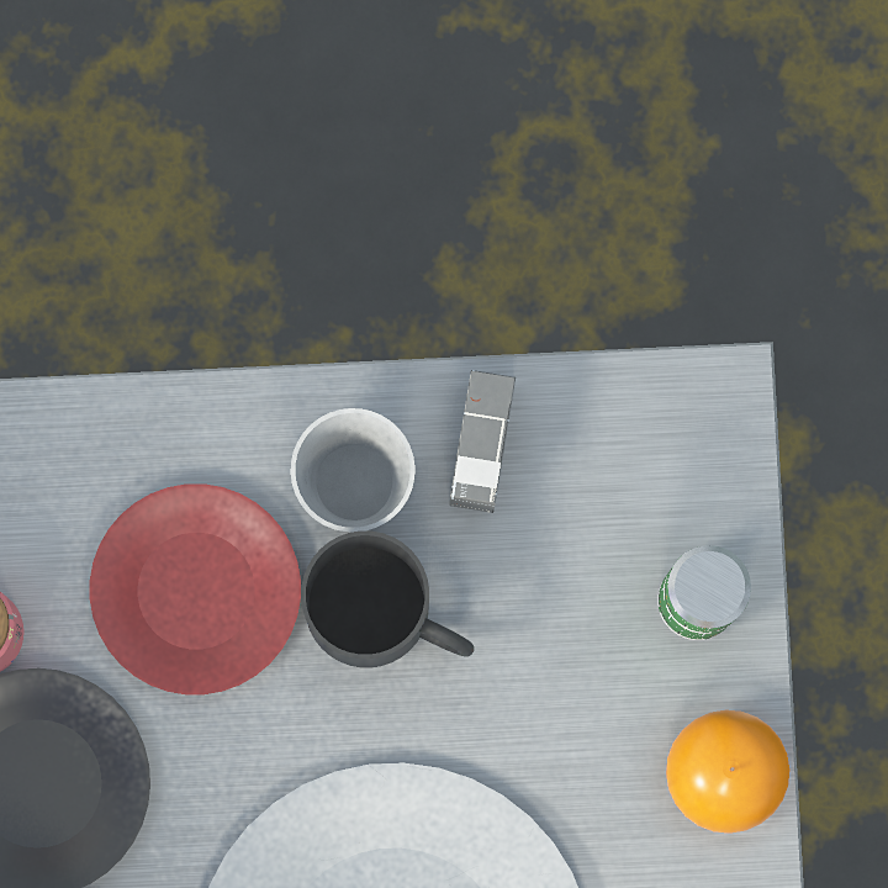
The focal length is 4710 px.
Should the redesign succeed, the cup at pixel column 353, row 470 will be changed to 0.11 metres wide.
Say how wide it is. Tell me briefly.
That'd be about 0.08 metres.
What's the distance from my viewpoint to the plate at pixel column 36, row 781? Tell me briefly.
3.12 metres, roughly.
